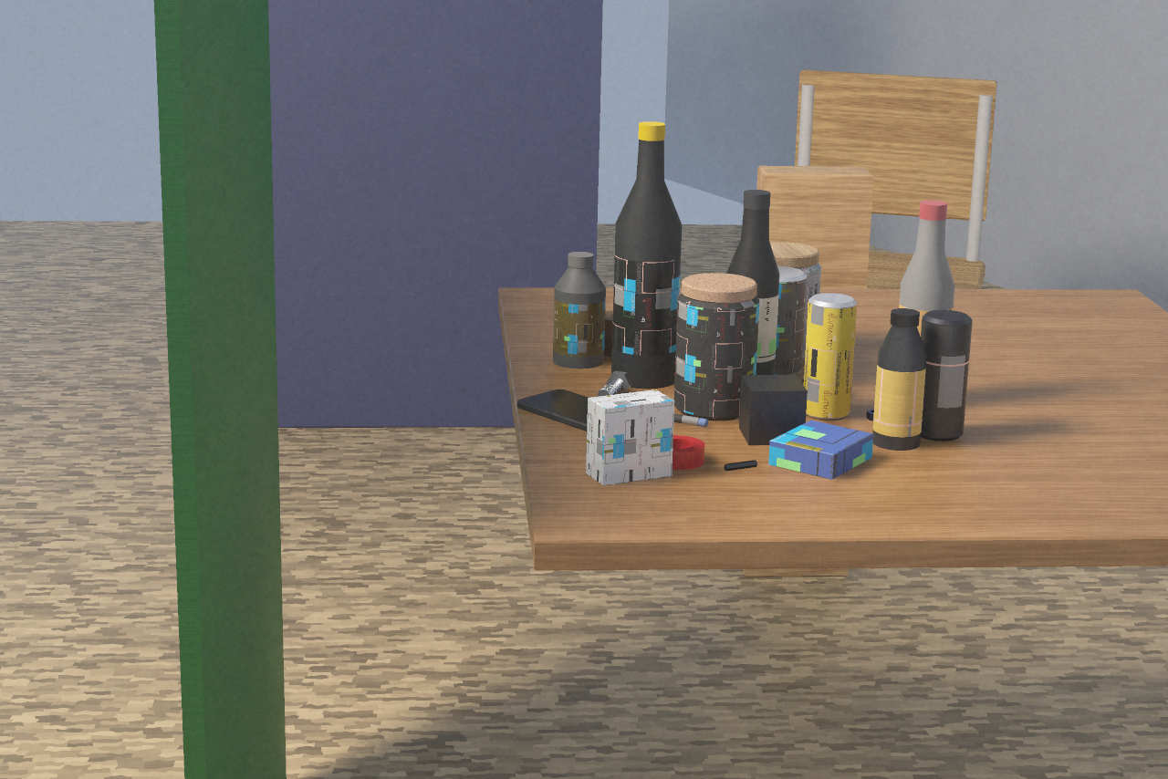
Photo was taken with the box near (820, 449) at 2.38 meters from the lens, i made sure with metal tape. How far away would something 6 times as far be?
14.28 meters

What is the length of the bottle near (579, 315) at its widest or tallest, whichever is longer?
0.16 meters

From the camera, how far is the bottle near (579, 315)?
2.77 meters

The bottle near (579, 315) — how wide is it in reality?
0.07 meters

